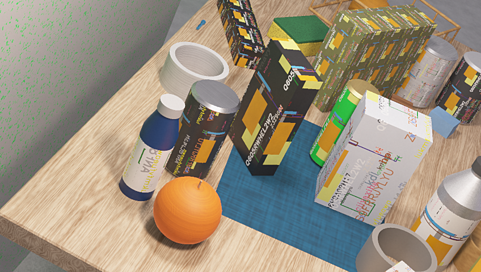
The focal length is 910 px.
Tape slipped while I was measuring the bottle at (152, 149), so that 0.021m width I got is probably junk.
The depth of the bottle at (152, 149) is 1.055m.
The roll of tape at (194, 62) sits 1.364m from the camera.
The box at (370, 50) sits 1.395m from the camera.
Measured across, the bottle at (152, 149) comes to 0.044m.
